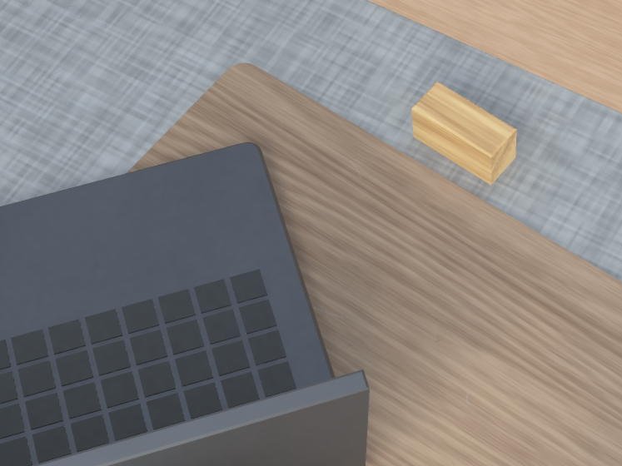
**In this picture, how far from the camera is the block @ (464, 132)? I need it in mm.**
Roughly 818 millimeters

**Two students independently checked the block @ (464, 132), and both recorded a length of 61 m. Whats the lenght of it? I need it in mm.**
I think there's been a mix-up: it looks like 61 millimeters, not 61 m.

